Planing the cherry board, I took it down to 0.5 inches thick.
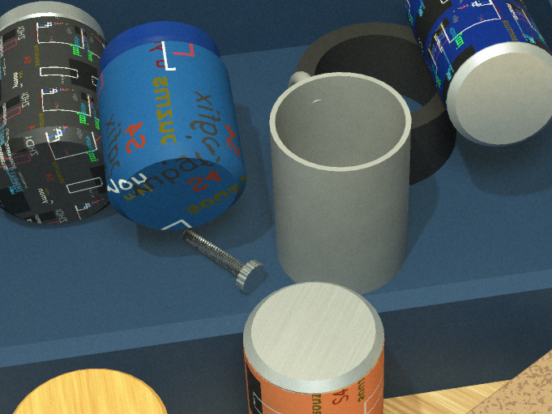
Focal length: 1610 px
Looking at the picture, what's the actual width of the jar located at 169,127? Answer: Around 2.9 inches.
